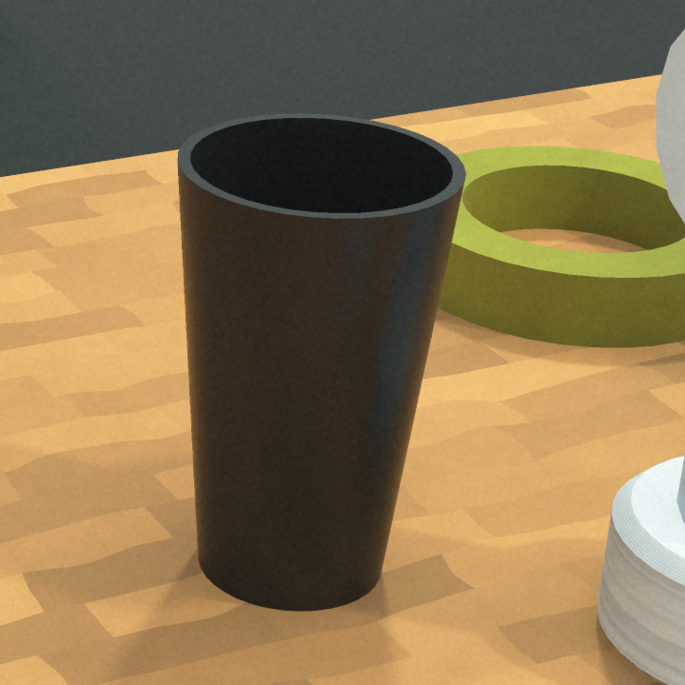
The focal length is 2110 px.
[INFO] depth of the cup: 48.2 centimetres
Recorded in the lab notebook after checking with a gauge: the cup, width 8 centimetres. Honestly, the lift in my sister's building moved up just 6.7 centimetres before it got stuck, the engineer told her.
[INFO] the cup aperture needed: 8 centimetres
